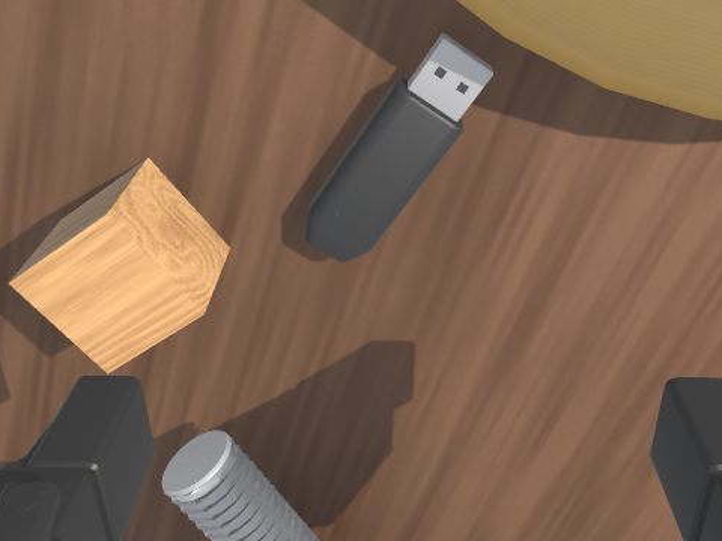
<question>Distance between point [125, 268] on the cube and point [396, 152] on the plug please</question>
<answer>57 millimetres</answer>
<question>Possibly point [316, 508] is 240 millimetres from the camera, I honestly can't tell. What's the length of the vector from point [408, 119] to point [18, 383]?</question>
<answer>124 millimetres</answer>
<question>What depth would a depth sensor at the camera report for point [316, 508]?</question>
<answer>221 millimetres</answer>
